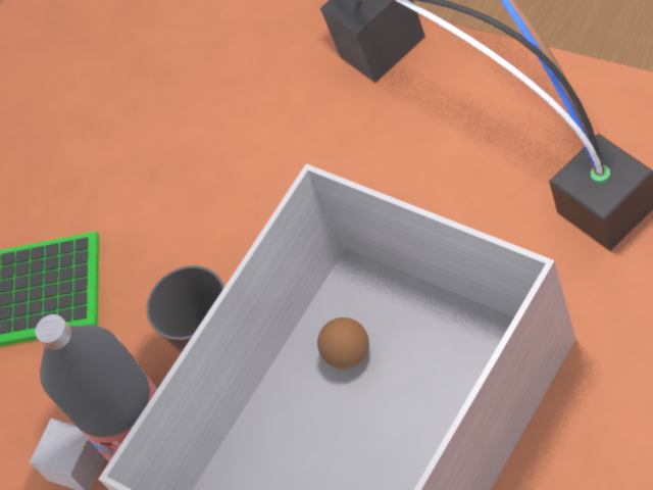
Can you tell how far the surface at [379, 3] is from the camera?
193 cm

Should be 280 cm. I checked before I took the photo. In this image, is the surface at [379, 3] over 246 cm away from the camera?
yes

